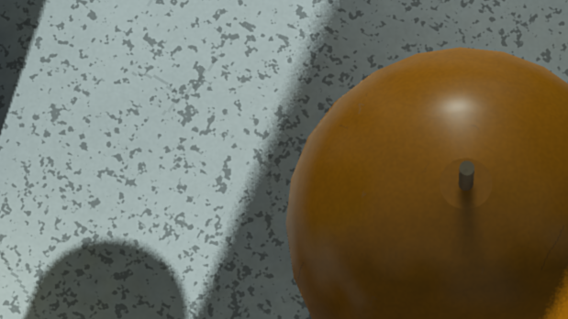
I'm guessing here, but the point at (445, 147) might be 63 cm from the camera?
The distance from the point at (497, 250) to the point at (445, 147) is 2 cm.
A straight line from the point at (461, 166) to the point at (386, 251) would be 2 cm long.
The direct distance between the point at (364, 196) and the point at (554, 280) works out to 3 cm.
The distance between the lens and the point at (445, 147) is 66 cm.
